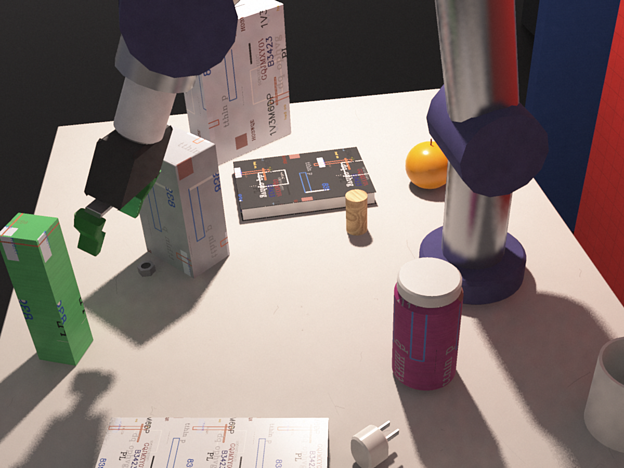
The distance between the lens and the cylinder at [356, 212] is 1000 millimetres.
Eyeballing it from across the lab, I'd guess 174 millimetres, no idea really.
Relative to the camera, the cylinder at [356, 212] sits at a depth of 1000 millimetres.
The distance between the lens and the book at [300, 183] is 1094 millimetres.
